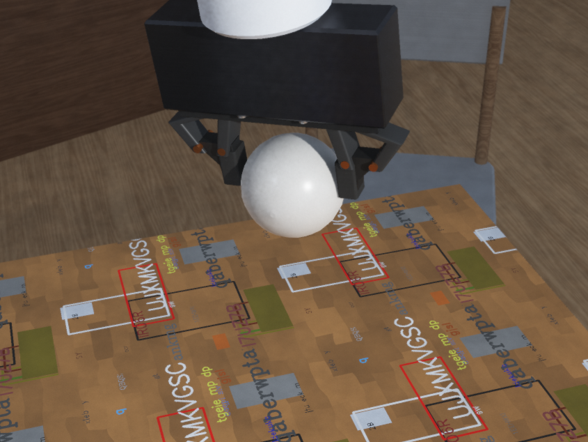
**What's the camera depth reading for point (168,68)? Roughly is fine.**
That's 49 centimetres.

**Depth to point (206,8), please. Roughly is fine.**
About 45 centimetres.

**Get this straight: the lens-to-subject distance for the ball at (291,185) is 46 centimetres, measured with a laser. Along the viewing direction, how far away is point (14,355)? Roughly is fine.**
Depth: 83 centimetres.

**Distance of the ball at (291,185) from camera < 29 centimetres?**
no

